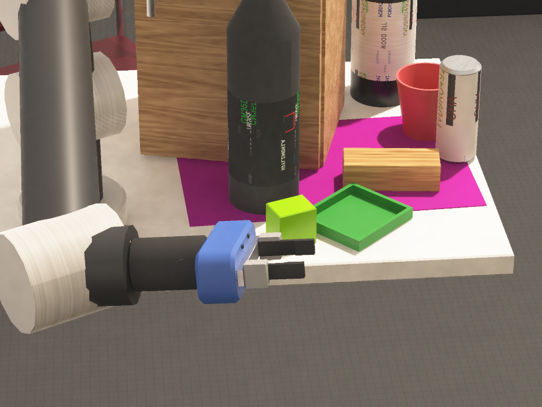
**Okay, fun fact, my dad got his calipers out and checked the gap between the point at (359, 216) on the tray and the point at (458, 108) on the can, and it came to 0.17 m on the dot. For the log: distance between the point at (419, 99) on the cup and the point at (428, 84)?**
0.06 m

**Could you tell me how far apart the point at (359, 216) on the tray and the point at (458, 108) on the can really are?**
0.17 m

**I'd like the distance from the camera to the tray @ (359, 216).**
1.93 m

